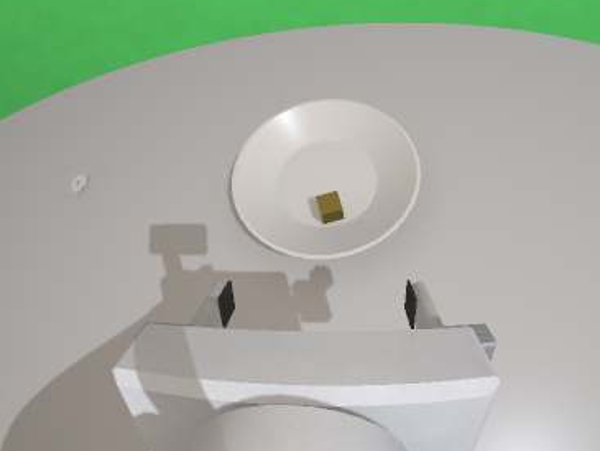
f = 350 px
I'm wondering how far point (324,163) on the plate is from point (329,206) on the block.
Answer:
54 mm
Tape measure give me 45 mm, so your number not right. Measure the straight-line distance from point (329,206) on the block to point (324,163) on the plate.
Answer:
45 mm
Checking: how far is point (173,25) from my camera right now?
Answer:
543 mm
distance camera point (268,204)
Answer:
239 mm
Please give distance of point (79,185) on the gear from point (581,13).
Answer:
823 mm
